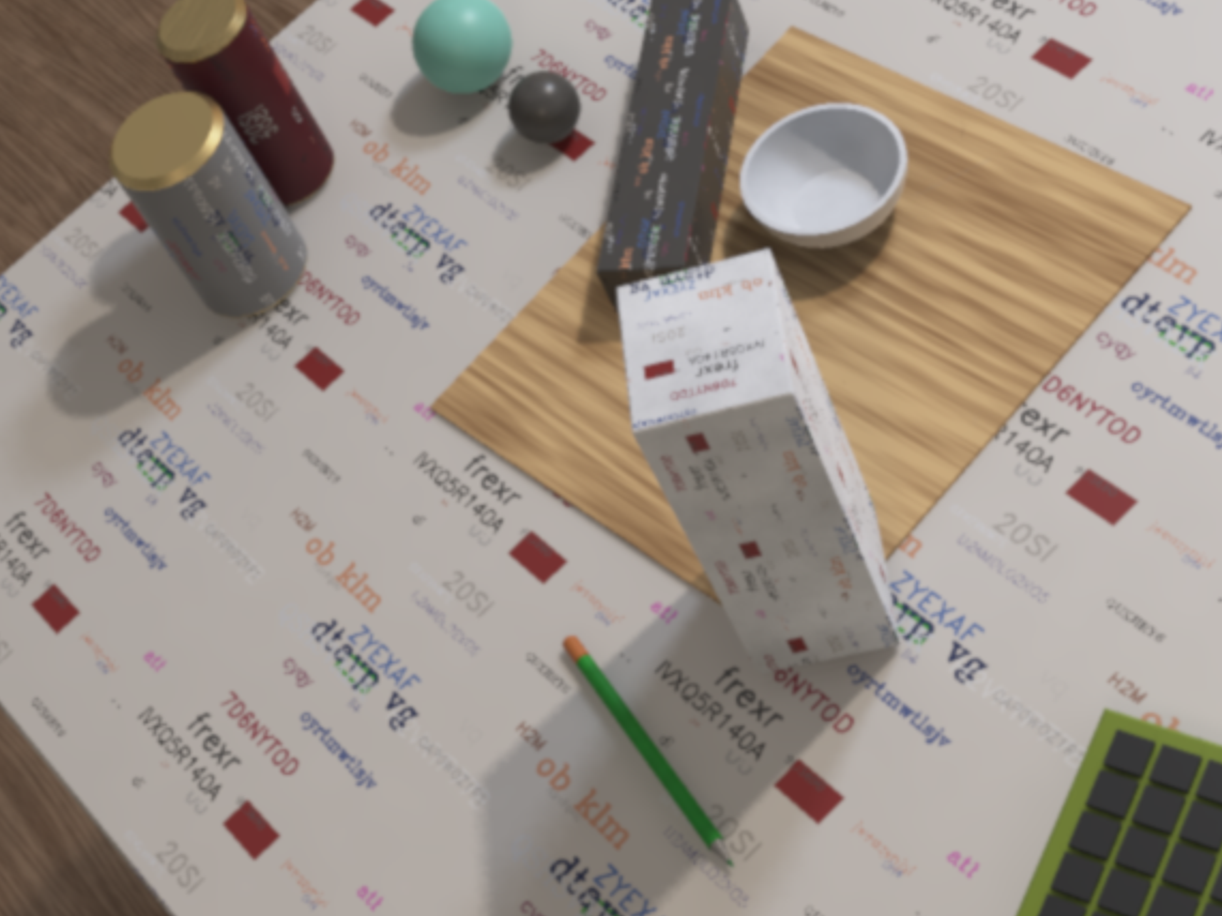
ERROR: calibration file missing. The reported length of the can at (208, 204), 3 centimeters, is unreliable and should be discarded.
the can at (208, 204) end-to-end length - 13 centimeters
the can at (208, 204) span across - 6 centimeters
